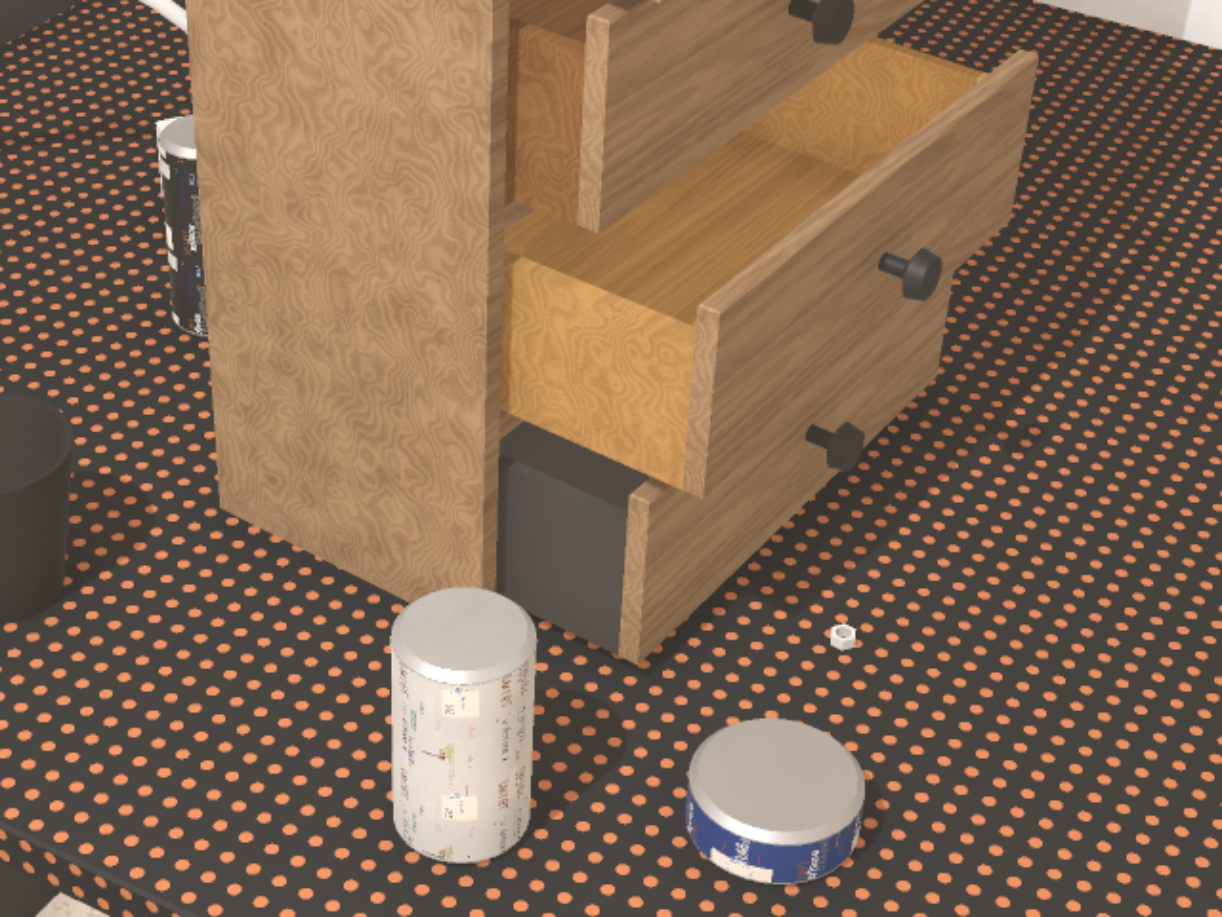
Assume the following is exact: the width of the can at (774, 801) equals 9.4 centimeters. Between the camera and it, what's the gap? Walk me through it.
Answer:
Actual size = 9.4 cm, as given
Edges: (688, 788), (860, 814)
Size in pixels = √((860 - 688)² + (814 - 788)²) = 174 px
Focal length ≈ 2280 px
Depth = focal length × actual size / size in pixels = 2280 × 9.4 / 174 = 123.2 cm
